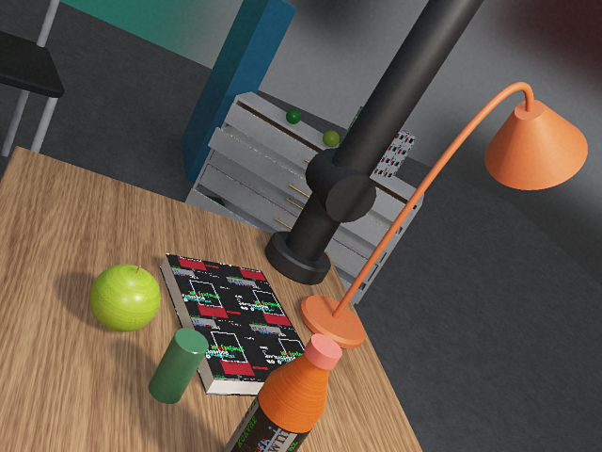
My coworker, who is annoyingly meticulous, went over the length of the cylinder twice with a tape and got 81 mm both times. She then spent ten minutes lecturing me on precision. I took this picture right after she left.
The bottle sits 508 mm from the camera.
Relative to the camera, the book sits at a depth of 766 mm.
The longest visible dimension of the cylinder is 81 mm.
